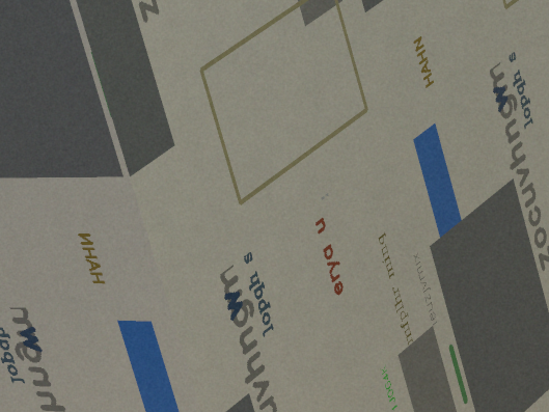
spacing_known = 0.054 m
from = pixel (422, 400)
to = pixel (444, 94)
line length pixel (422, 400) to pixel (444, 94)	0.054 m
